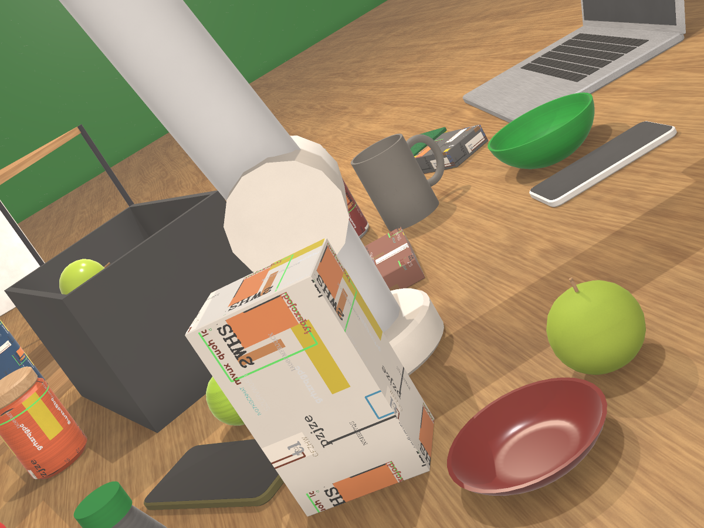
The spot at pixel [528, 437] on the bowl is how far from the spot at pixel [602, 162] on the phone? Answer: 435 millimetres
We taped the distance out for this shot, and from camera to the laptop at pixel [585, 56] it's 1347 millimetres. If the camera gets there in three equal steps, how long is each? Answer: 449 millimetres
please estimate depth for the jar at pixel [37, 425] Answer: 976 millimetres
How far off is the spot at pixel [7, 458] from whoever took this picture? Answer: 1136 millimetres
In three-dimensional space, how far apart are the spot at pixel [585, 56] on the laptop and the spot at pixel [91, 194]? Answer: 2463 millimetres
